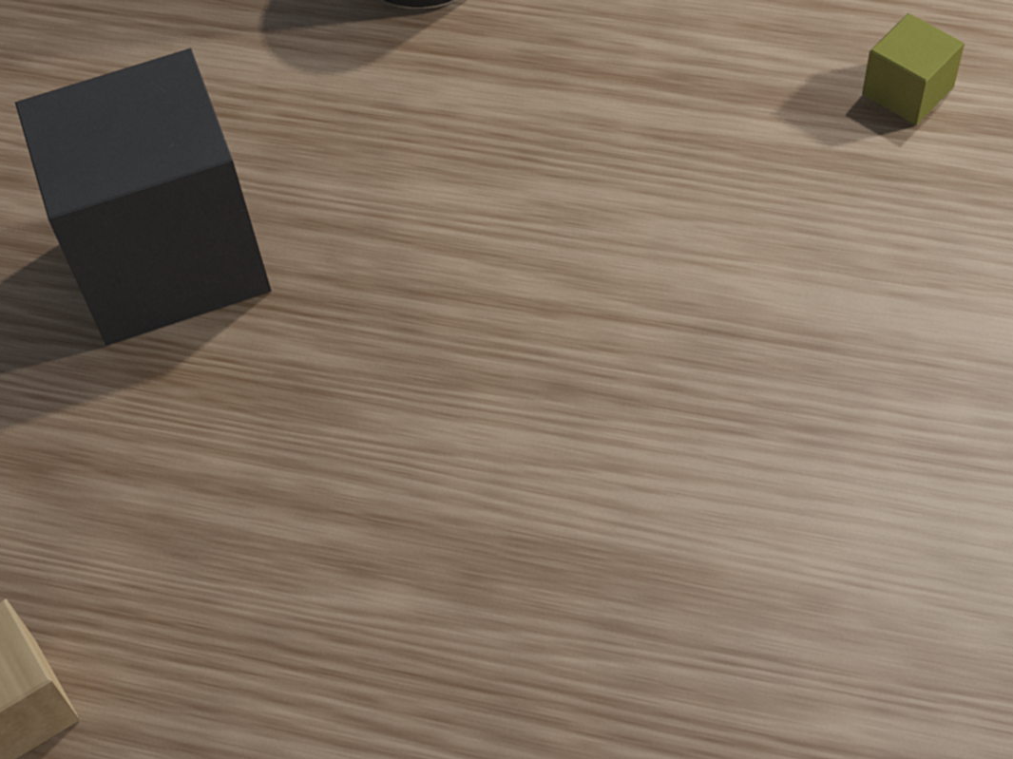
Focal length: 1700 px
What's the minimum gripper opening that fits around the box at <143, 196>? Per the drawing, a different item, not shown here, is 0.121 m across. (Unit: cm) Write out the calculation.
Depth ~ 72.4 cm
Opposite edges: (52, 226), (234, 170)
Apparent span = sqrt((234 - 52)**2 + (226 - 170)**2) = 190 px
Physical span = depth * apparent span / focal length = 72.4 * 190 / 1700 = 8.1 cm
